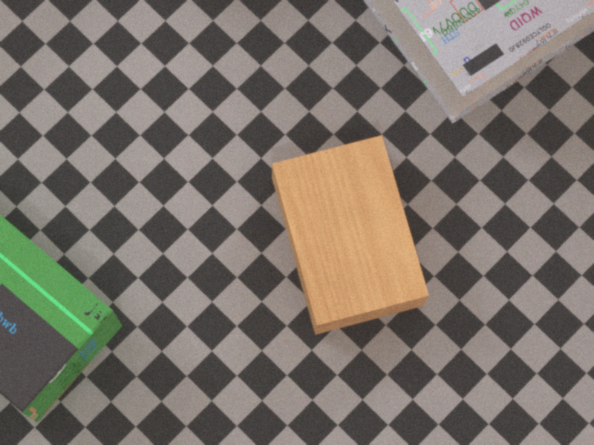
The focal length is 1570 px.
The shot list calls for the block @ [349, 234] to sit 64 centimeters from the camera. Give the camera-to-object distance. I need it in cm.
around 55.9 cm
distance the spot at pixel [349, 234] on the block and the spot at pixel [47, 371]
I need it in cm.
around 11.7 cm
